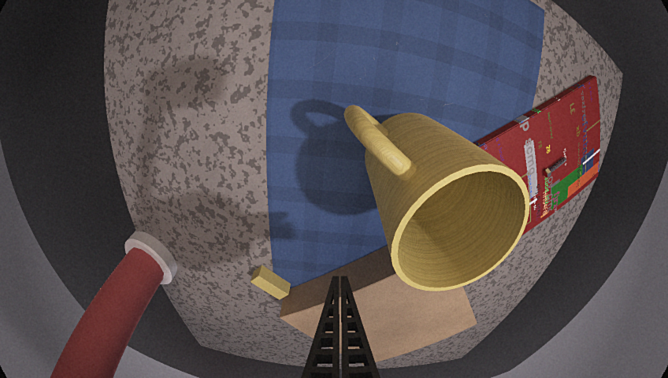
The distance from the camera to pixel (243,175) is 0.21 m.
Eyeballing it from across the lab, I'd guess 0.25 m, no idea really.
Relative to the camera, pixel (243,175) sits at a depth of 0.21 m.
